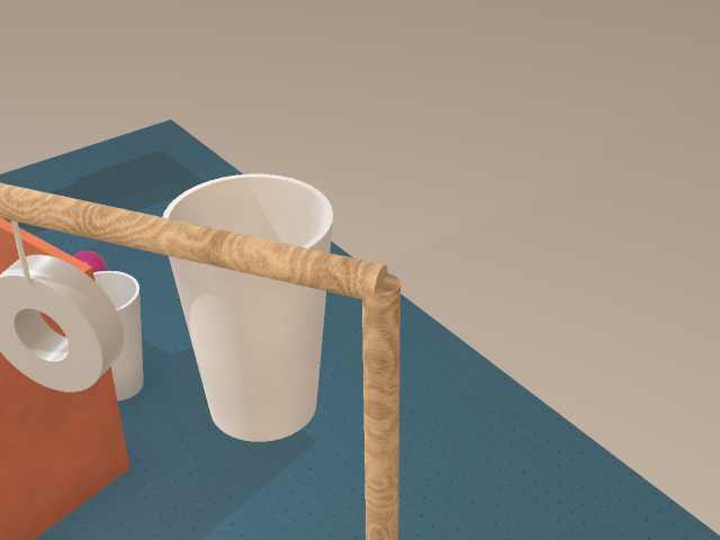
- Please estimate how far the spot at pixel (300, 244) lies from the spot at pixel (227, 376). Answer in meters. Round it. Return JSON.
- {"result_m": 0.07}
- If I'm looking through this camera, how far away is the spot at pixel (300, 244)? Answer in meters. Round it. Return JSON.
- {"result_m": 0.54}
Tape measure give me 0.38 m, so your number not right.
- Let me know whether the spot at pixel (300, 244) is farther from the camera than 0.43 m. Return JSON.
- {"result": false}
